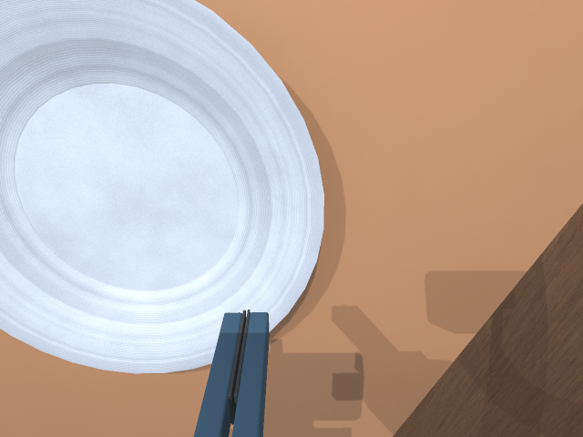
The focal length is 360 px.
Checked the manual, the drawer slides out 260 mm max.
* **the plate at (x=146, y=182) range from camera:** 174 mm.
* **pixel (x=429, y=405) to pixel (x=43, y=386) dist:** 1228 mm.
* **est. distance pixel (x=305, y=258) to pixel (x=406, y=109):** 82 mm.
